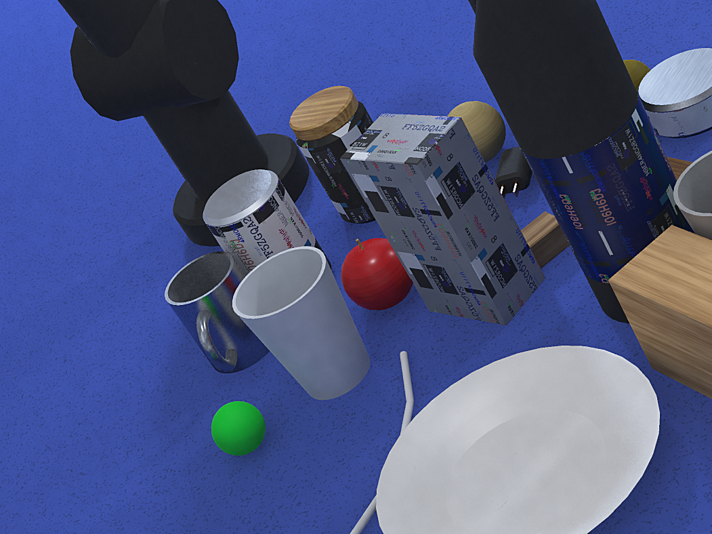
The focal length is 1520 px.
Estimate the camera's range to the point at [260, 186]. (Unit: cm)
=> about 129.8cm
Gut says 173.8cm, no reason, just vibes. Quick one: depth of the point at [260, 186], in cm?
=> about 129.8cm
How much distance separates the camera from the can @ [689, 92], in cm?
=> about 124cm
